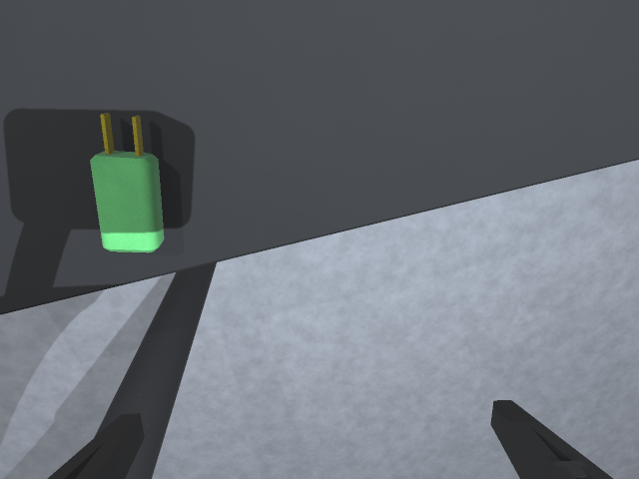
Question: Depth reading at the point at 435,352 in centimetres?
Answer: ~150cm.

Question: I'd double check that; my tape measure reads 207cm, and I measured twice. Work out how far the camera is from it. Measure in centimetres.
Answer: 207cm.

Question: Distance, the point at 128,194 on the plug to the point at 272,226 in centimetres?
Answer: ~9.7cm.

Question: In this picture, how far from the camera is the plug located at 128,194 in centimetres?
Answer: ~22.9cm.

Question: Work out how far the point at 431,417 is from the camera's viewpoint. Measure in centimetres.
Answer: ~227.9cm.

